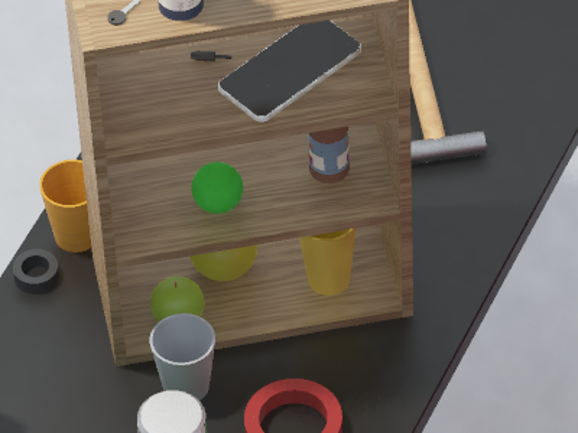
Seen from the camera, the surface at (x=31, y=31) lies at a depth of 6.1 m.
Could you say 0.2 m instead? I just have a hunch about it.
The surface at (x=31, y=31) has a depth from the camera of 6.1 m.
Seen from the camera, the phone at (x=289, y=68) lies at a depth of 4.4 m.
